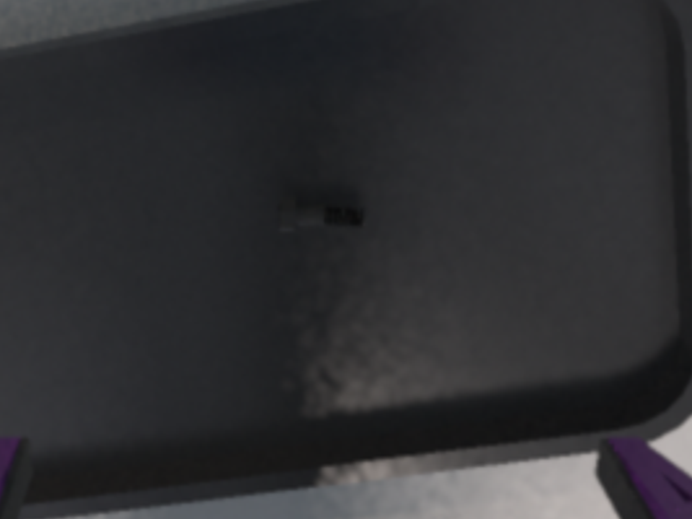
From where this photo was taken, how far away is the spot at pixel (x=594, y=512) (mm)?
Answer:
268 millimetres
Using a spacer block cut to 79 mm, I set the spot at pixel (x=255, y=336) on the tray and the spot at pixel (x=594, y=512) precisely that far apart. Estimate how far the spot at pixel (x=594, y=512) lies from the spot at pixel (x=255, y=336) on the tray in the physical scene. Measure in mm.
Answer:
79 millimetres
